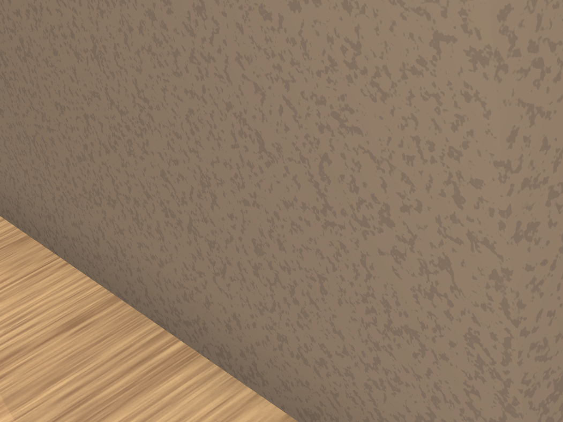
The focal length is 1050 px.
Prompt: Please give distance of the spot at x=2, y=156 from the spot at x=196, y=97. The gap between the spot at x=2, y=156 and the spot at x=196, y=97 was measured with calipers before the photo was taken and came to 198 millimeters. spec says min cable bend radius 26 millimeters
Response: 198 millimeters

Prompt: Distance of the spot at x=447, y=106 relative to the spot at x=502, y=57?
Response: ~19 millimeters

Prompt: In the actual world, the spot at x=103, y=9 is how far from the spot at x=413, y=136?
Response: ~137 millimeters

